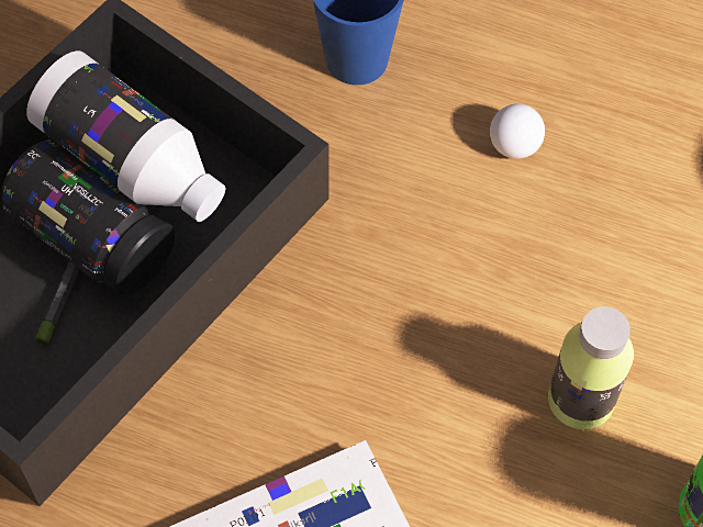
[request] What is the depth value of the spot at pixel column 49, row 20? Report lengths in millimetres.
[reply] Roughly 1231 mm
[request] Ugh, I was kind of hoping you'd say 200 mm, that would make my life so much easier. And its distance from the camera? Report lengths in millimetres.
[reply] Roughly 1231 mm
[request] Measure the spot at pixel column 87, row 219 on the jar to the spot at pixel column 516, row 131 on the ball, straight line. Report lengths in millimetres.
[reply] Roughly 310 mm
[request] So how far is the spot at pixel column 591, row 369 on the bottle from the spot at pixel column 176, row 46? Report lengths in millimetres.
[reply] Roughly 373 mm
